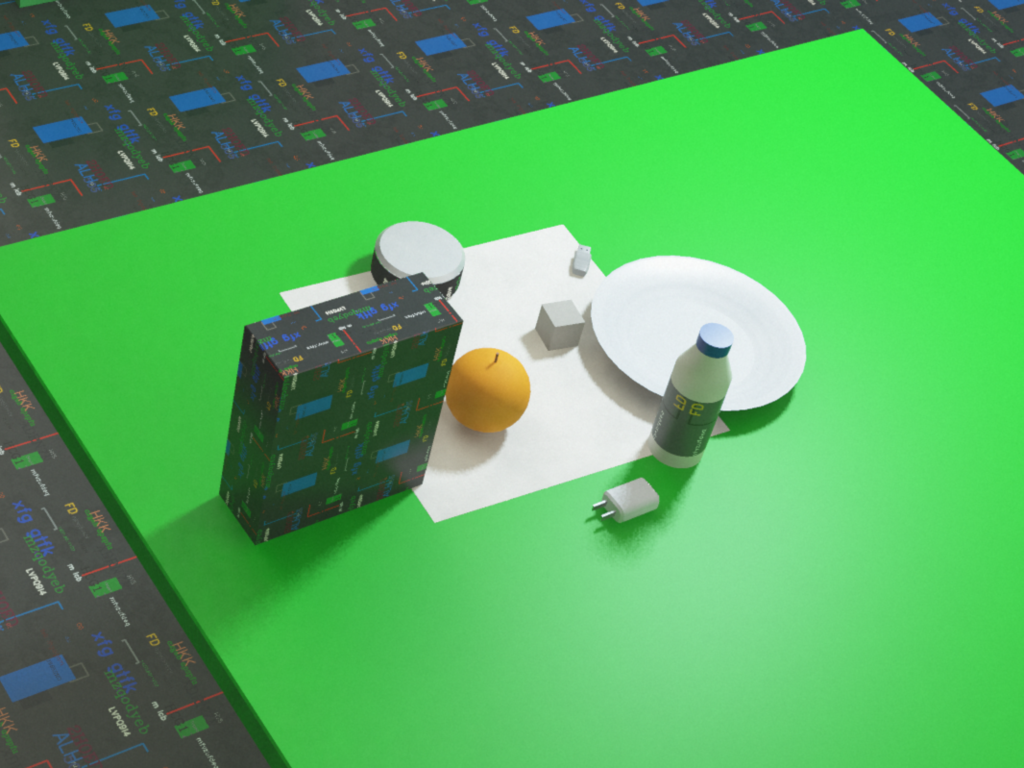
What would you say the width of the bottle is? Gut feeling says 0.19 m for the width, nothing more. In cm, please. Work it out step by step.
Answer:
Distance ≈ 179.2 cm
Edge pixels: (667, 384), (722, 404)
Apparent span = √((722 − 667)² + (404 − 384)²) = 59 px
Focal length ≈ 2090 px
Actual span = distance × apparent span / focal length = 179.2 × 59 / 2090 = 5.1 cm
